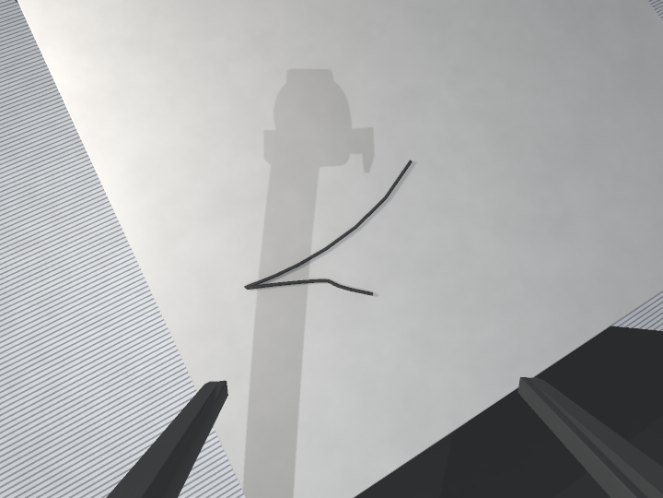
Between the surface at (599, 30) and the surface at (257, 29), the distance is 51.8 cm.
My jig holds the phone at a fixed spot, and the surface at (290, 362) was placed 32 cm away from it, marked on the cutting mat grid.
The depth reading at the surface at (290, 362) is 32 cm.
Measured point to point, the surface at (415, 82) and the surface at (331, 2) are 16.1 cm apart.
